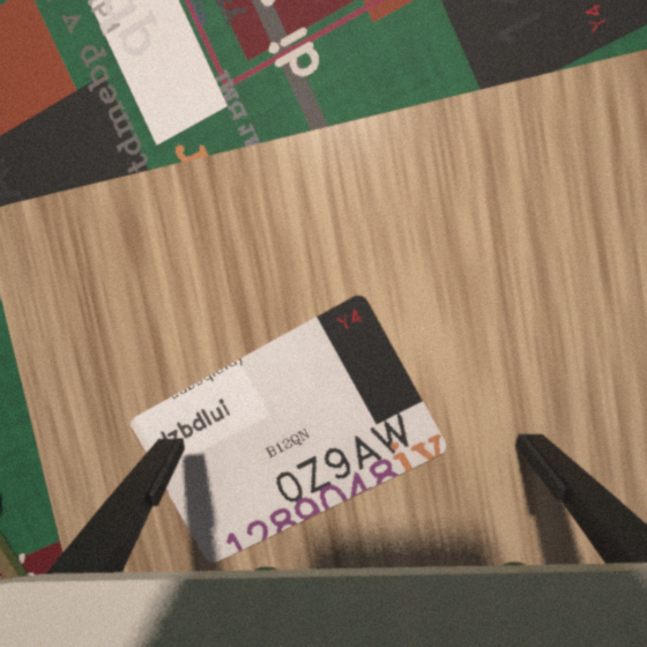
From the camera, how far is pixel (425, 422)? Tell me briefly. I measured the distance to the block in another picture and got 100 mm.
Pixel (425, 422) sits about 112 mm away.
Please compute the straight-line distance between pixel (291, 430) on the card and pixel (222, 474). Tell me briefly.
That's roughly 27 mm.
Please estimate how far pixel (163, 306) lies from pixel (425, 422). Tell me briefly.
88 mm or so.
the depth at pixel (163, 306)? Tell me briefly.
118 mm from the camera.
